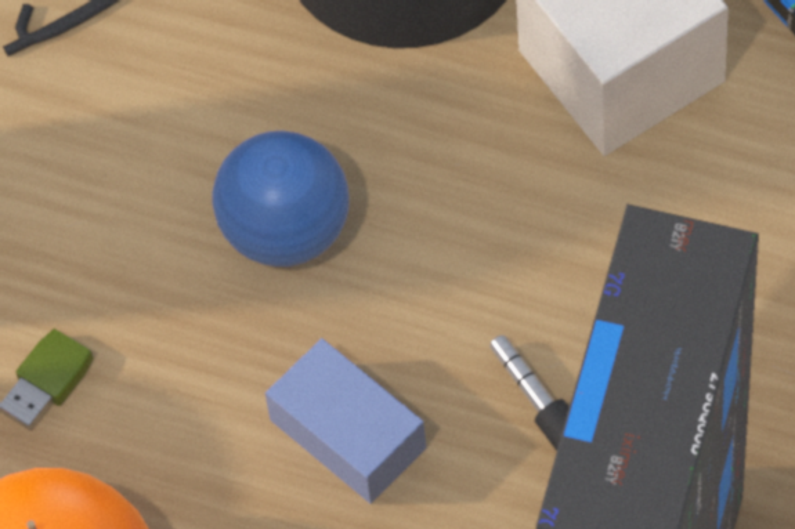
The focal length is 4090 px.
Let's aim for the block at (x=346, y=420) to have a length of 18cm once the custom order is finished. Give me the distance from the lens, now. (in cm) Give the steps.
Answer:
Actual span ≈ 4.7 cm
Edge pixels: (287, 371), (404, 468)
Span in pixels = sqrt((404 - 287)^2 + (468 - 371)^2) = 152 px
Depth = focal length * actual span / span in pixels = 4090 * 4.7 / 152 = 126.5 cm
